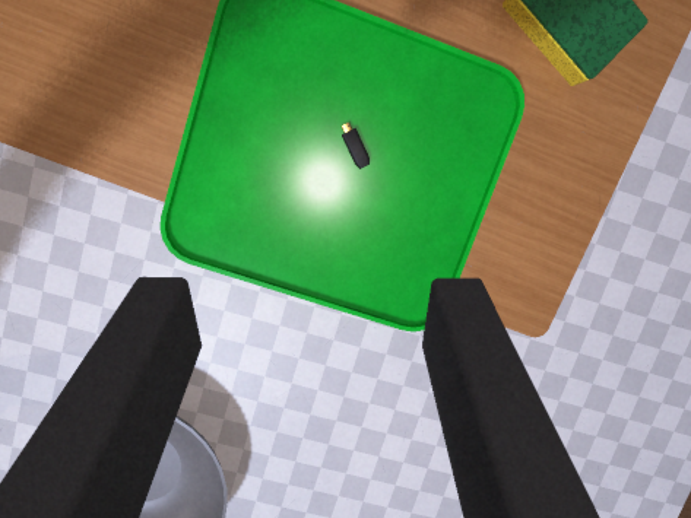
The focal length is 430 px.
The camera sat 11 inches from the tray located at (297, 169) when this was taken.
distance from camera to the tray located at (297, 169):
11 inches.
